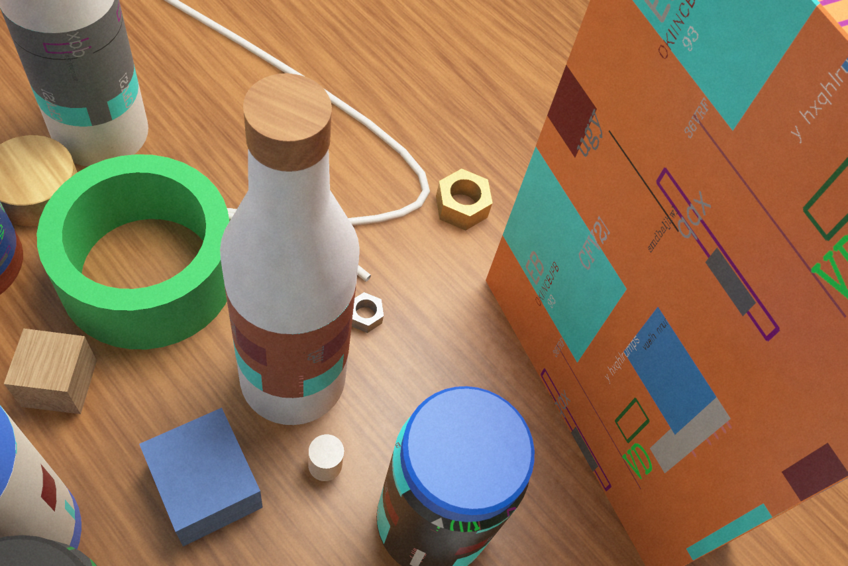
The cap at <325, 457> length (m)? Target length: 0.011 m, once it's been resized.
0.025 m
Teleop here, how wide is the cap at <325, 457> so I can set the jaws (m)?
0.018 m
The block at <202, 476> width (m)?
0.043 m
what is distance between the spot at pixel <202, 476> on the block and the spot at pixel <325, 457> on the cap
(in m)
0.063 m
